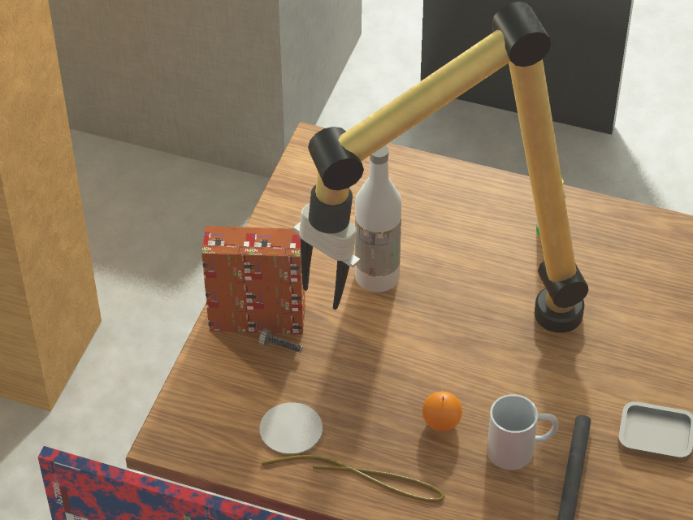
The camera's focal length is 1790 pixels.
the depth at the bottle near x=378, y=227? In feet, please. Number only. 9.6
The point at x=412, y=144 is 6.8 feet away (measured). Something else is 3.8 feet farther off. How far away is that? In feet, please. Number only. 10.6
